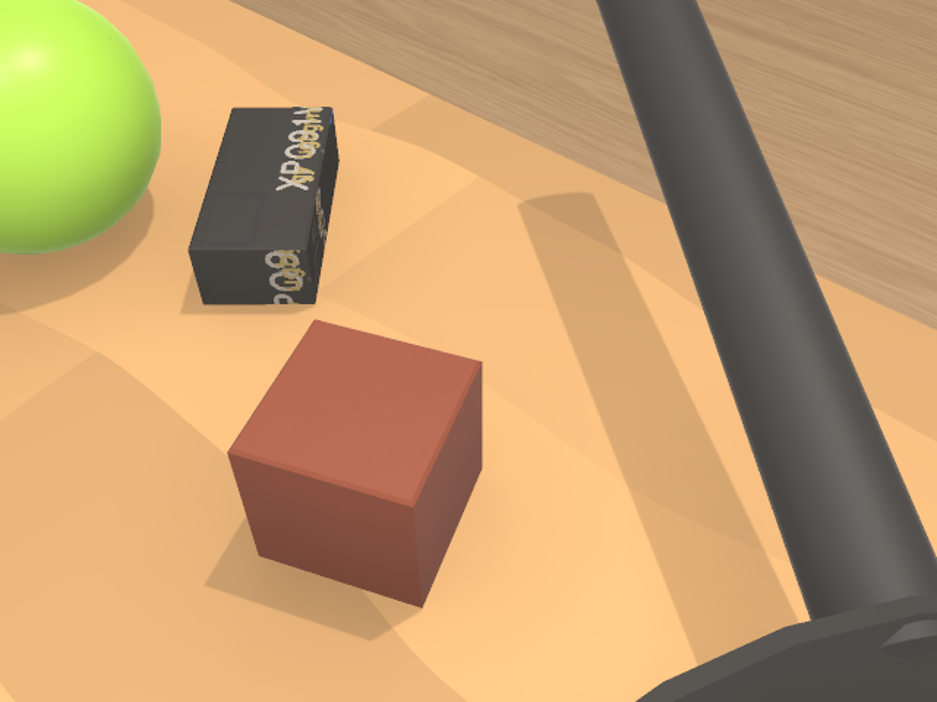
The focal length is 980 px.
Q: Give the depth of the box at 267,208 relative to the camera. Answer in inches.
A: 10
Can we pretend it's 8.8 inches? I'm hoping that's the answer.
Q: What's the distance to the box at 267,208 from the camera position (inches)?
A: 10
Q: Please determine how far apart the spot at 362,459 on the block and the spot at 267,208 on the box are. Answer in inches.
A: 4
